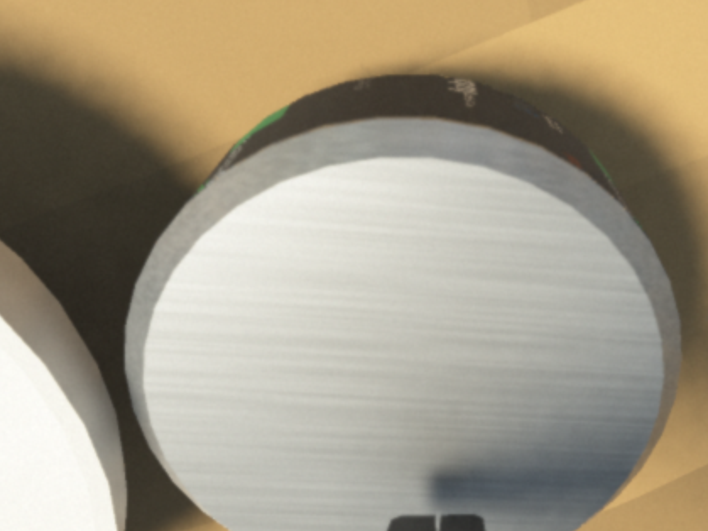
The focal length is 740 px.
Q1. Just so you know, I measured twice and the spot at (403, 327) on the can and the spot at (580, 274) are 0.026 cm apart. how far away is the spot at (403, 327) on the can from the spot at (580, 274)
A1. I think there's been a mix-up: it looks like 0.026 meters, not 0.026 cm.

